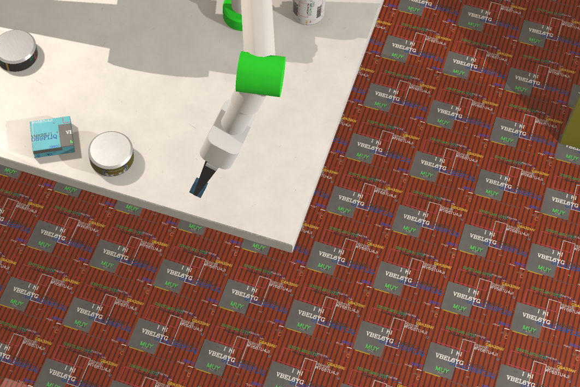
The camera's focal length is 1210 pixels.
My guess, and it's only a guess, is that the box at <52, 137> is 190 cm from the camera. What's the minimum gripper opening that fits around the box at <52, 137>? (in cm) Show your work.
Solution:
Depth ≈ 232.0 cm
Endpoints: (31, 139), (72, 134)
Size in the image = sqrt((72 - 31)^2 + (139 - 134)^2) = 41 px
Physical size = depth * size in the image / focal length = 232.0 * 41 / 1210 = 7.9 cm
